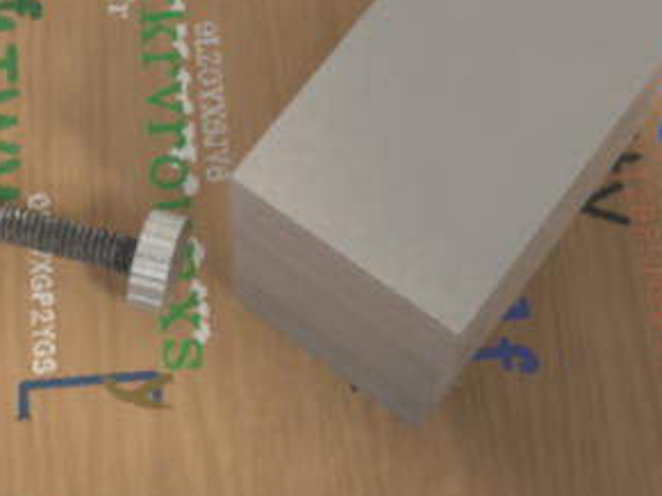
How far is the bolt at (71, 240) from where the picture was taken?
~0.282 m
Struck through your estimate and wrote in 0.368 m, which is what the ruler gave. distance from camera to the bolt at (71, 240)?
0.368 m
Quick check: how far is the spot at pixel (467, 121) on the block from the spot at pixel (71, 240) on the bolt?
~0.109 m
